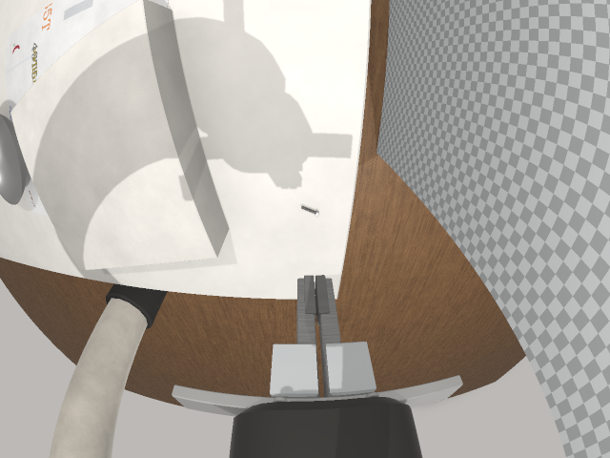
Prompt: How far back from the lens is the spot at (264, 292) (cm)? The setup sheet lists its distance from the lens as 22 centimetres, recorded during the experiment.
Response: The depth is 22 centimetres.

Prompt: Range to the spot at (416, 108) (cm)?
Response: The depth is 42.3 centimetres.

